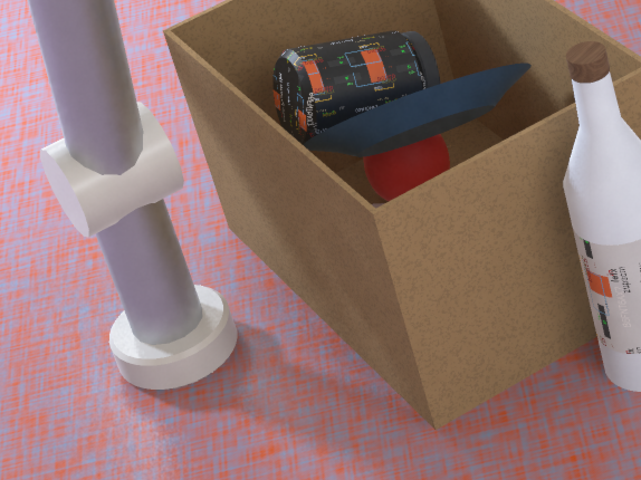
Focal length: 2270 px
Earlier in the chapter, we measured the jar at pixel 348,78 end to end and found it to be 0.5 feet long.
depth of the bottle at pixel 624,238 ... 6.1 feet
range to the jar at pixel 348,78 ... 6.9 feet
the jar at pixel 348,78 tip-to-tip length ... 0.5 feet
